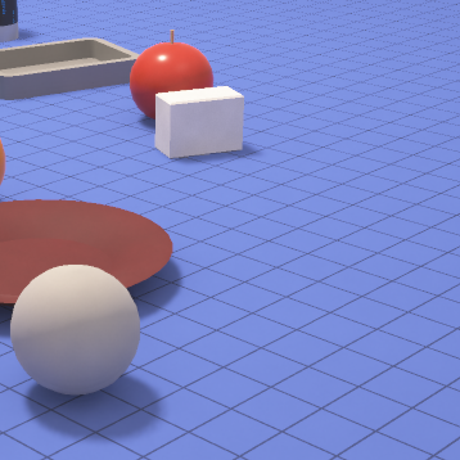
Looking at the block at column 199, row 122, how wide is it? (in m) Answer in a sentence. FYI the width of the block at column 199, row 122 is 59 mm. That's given as 0.059 m.
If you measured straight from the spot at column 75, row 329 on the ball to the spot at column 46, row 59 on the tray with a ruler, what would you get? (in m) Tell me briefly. Straight line: 0.607 m.
